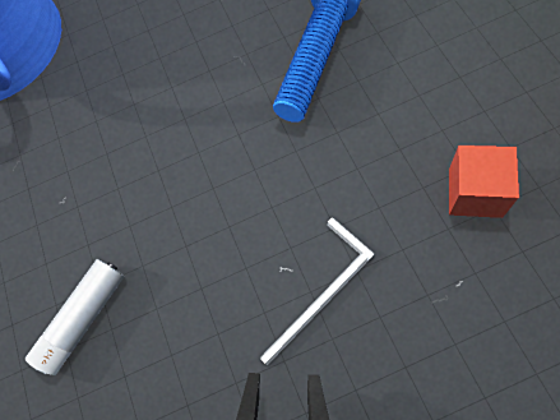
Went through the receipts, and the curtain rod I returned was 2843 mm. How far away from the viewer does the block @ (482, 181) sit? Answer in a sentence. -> The z-distance from the camera to the block @ (482, 181) is 189 mm.
